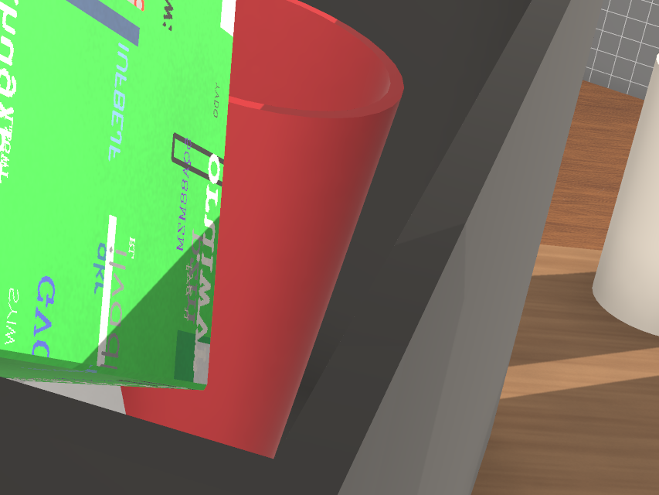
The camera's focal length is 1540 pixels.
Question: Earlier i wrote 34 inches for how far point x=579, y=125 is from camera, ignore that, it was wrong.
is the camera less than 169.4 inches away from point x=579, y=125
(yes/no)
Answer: Yes

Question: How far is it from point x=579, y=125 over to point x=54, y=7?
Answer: Going straight from point x=579, y=125 to point x=54, y=7 covers 107.7 inches.

